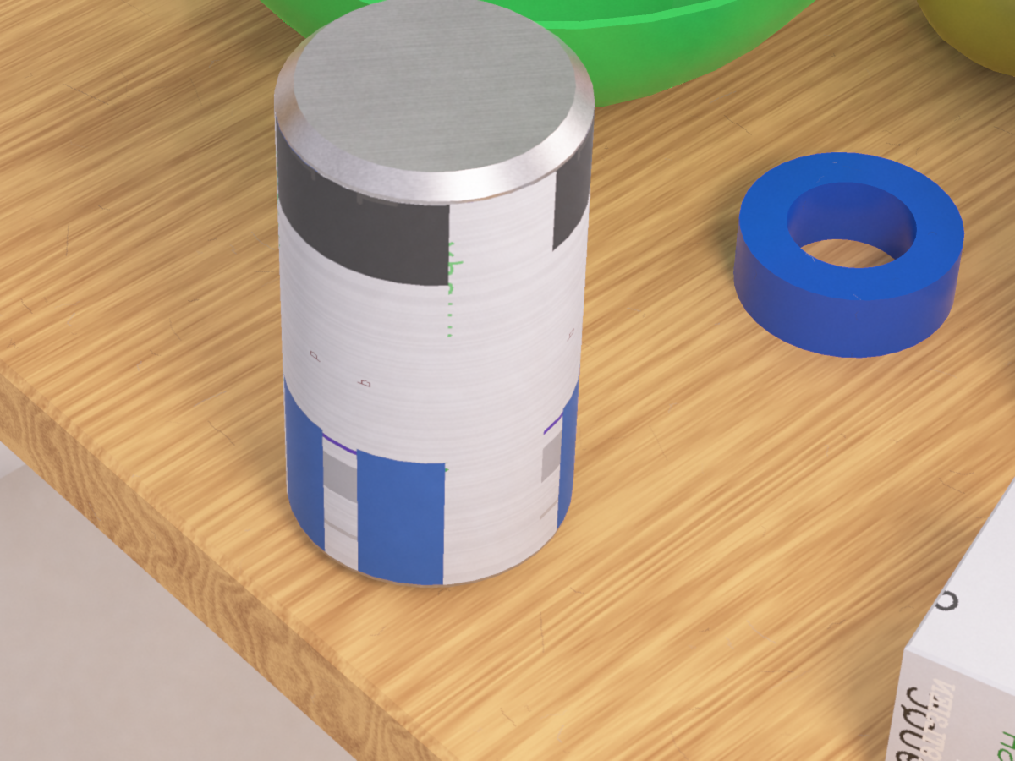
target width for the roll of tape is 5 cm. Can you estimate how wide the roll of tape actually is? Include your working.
Depth: about 77.4 cm
Opposite edges: (736, 239), (958, 270)
Size in pixels = sqrt((958 - 736)^2 + (270 - 239)^2) = 224 px
Focal length: about 3180 px
True size = depth * size in pixels / focal length = 77.4 * 224 / 3180 = 5.5 cm
